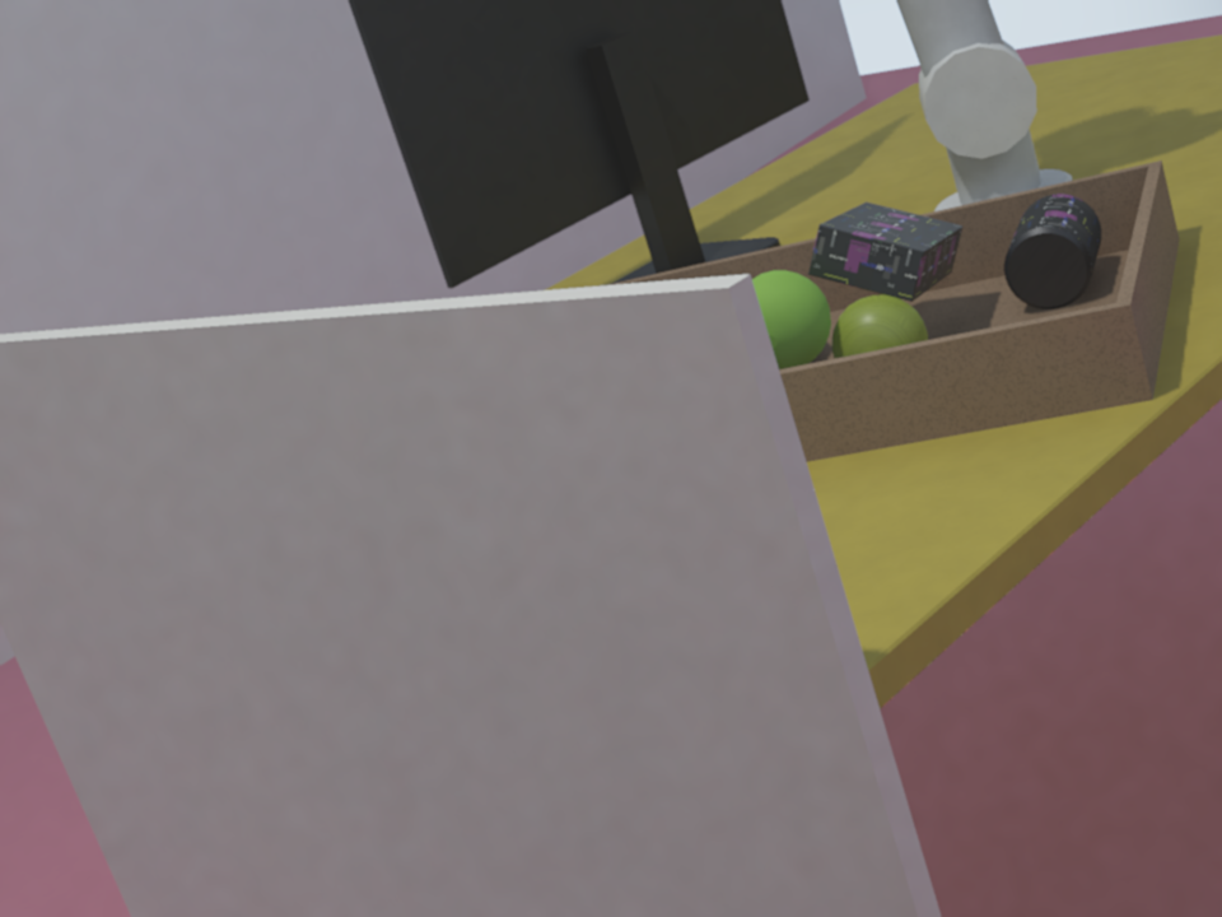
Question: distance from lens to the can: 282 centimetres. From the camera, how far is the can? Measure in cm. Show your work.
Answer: Depth = 282.0 cm (given)
Answer: 282.0 cm
